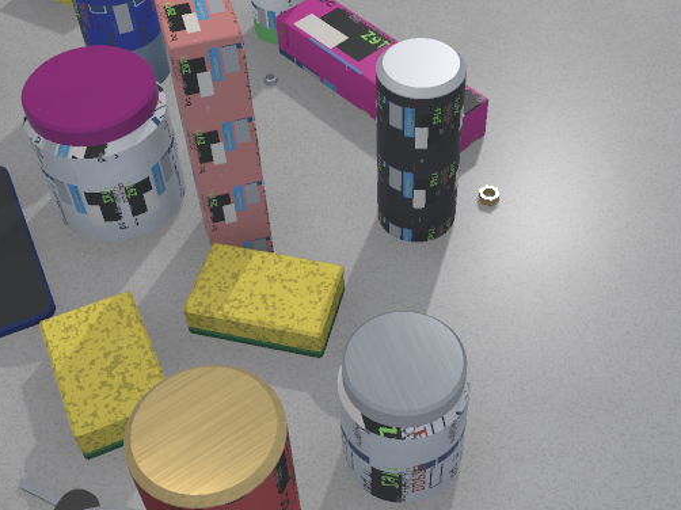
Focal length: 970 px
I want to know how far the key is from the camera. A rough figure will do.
21 inches

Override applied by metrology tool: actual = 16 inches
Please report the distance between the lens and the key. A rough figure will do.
16 inches

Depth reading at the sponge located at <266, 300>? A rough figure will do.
18 inches

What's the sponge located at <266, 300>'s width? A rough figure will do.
2 inches

